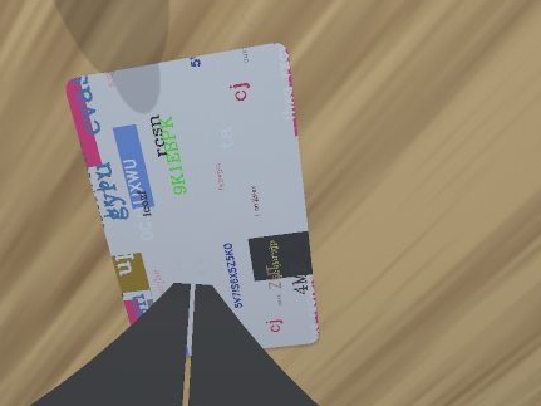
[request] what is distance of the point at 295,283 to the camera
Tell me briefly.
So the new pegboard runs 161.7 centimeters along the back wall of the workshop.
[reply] Its depth is about 13.3 centimeters.
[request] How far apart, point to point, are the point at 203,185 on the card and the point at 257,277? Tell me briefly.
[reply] 3.1 centimeters
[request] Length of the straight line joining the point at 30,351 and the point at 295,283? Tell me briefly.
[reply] About 8.4 centimeters apart.
